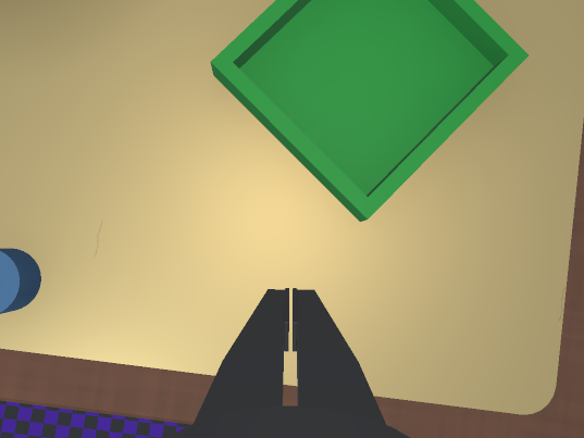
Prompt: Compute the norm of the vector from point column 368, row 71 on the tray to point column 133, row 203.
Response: 0.132 metres.

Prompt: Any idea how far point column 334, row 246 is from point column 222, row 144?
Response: 0.074 metres.

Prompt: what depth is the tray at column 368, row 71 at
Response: 0.278 metres.

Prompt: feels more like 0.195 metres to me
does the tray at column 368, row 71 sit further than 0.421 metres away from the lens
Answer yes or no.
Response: No.

